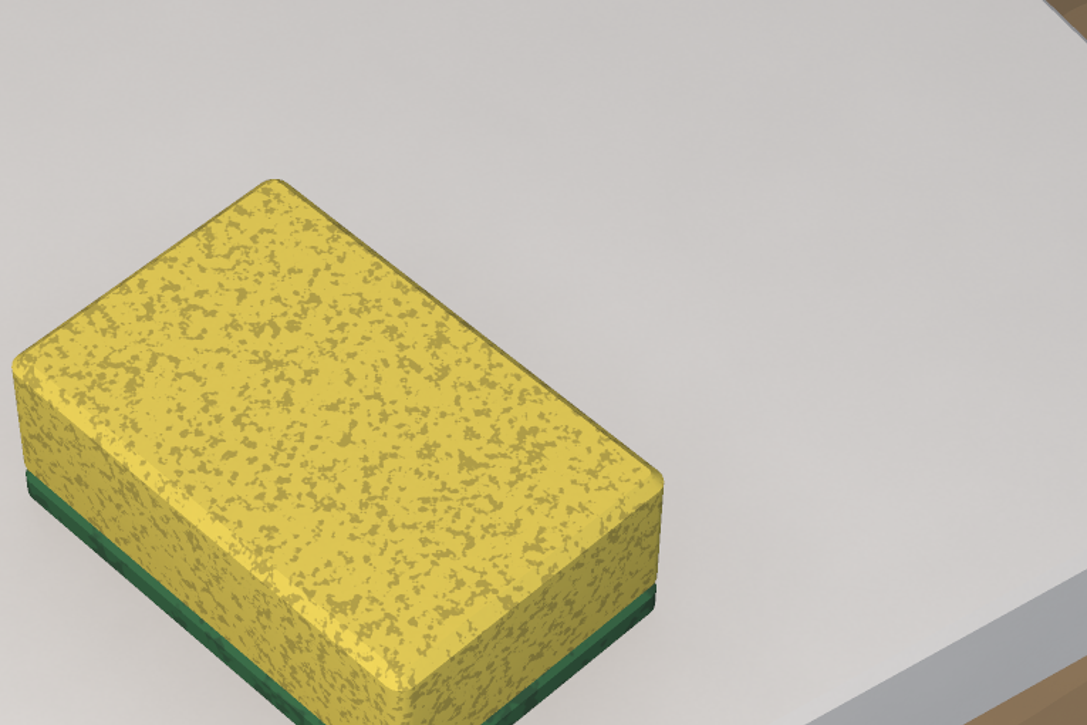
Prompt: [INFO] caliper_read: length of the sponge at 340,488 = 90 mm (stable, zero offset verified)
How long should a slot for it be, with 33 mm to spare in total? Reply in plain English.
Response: It works out to 123 mm.

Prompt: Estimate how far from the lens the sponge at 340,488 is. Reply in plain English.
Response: The camera is 583 mm from the sponge at 340,488.

